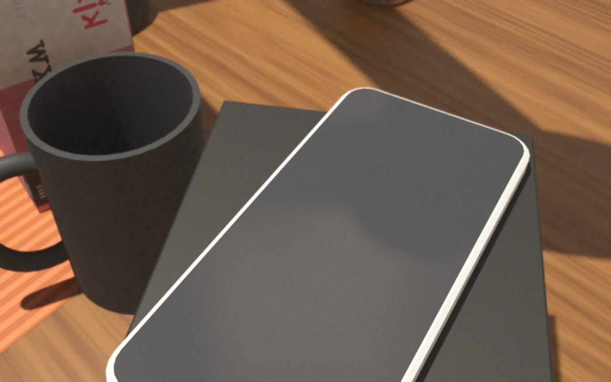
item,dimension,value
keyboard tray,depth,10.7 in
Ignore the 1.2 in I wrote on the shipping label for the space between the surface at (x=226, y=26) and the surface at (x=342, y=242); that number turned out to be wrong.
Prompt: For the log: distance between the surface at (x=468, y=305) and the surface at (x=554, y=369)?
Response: My estimate is 5.8 in.

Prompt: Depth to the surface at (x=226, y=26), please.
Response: I'd estimate 20.7 in.

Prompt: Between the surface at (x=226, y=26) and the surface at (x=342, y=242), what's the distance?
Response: approx 13.9 in

